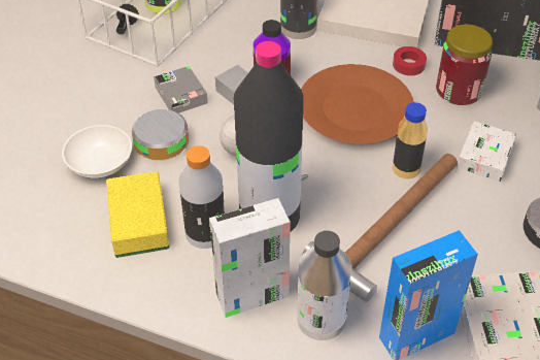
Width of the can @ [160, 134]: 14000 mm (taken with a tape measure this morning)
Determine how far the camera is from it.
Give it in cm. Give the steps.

14000 mm can't be right, so I'll go by the picture.
True span ≈ 8.4 cm
Edge pixels: (132, 134), (188, 134)
Span in pixels = 188 - 132 = 56 px
Focal length ≈ 820 px
Distance from the camera = focal length · true span / span in pixels = 820 · 8.4 / 56 = 123.0 cm
